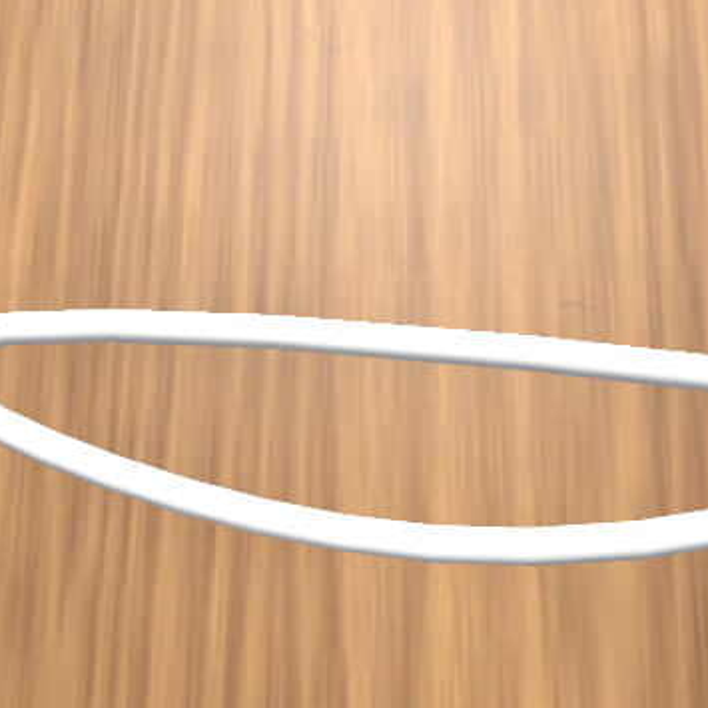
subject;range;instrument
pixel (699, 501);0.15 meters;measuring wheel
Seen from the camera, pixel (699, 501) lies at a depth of 0.15 meters.
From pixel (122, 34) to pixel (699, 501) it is 0.12 meters.
